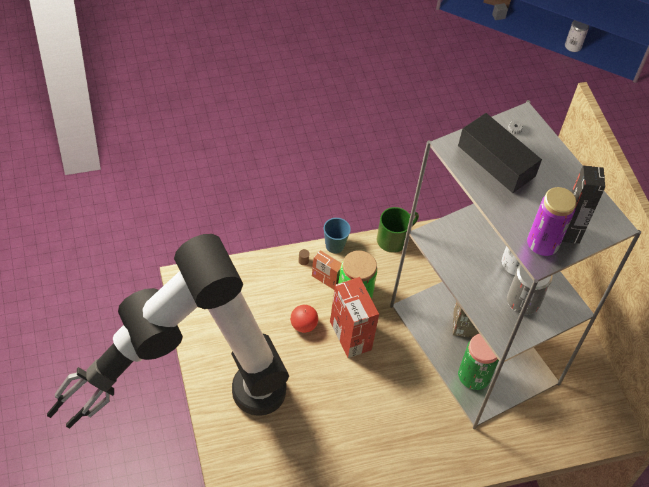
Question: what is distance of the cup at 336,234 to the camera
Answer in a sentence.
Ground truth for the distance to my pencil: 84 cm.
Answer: Along the camera's viewing axis, the cup at 336,234 is 280 cm out.

